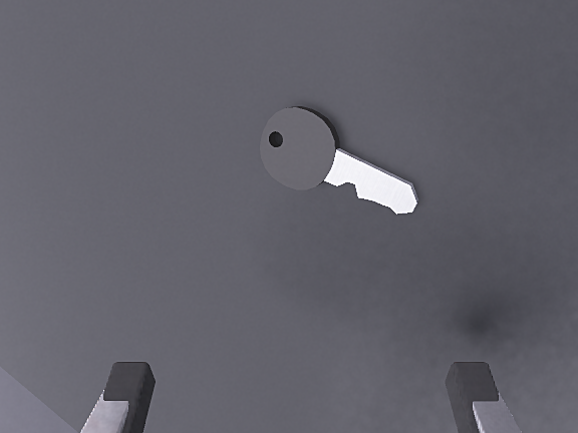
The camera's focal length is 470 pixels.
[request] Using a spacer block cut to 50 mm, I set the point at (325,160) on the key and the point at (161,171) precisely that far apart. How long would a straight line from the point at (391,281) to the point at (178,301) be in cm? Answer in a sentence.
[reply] Measured in 3D, the distance from the point at (391,281) to the point at (178,301) is 6.6 cm.
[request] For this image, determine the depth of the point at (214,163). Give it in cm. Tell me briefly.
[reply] The depth of the point at (214,163) is 11.9 cm.
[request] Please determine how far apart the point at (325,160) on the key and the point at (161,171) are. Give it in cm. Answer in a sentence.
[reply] The direct distance between the point at (325,160) on the key and the point at (161,171) works out to 5 cm.
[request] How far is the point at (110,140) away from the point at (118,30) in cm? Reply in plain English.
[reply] Straight-line distance, the point at (110,140) to the point at (118,30): 3 cm.
